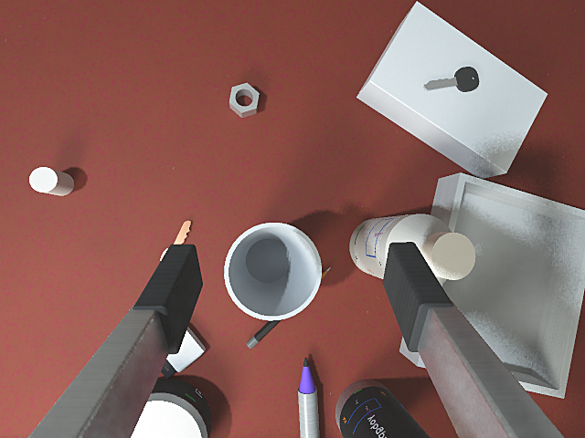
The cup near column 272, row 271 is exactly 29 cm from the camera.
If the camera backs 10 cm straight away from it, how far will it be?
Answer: That would be 39 cm.
